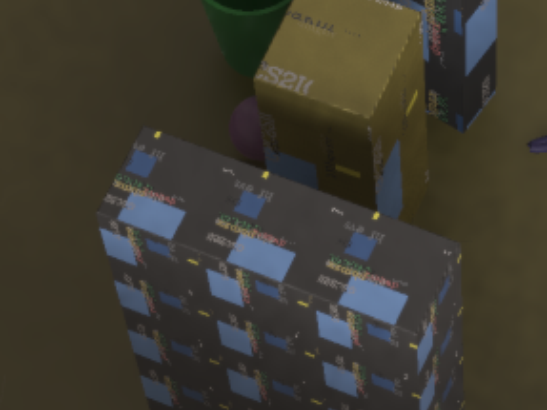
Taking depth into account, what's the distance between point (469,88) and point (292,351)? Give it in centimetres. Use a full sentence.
The straight-line distance between point (469,88) and point (292,351) is 30 centimetres.
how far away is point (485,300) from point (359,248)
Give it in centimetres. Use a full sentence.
As the crow flies, point (359,248) to point (485,300) is 30 centimetres.
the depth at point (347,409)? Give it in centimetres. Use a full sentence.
In camera coordinates, point (347,409) has a depth of 146 centimetres.
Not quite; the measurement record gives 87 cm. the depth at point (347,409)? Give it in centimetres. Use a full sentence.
The distance between the lens and point (347,409) is 87 centimetres.
